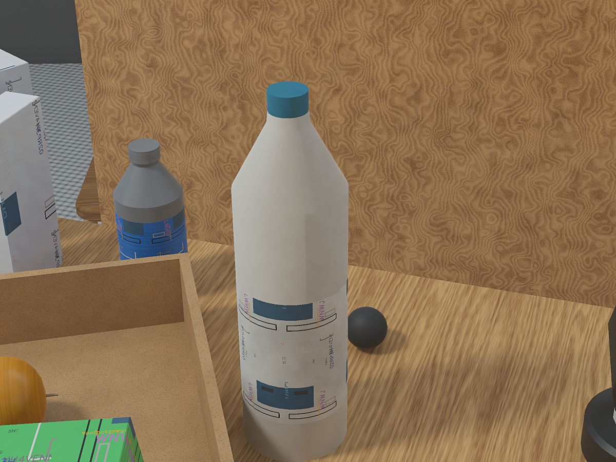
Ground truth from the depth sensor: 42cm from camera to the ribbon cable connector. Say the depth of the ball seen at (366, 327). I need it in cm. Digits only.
103.1
